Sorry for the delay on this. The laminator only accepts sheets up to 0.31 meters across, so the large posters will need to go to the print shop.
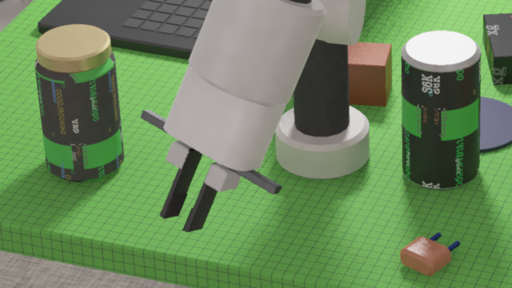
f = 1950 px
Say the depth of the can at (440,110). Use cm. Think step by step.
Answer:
Physical size ≈ 6.5 cm
Edges: (401, 110), (480, 110)
Size in pixels = 480 − 401 = 79 px
Depth = focal length × physical size / size in pixels = 1950 × 6.5 / 79 = 160.4 cm
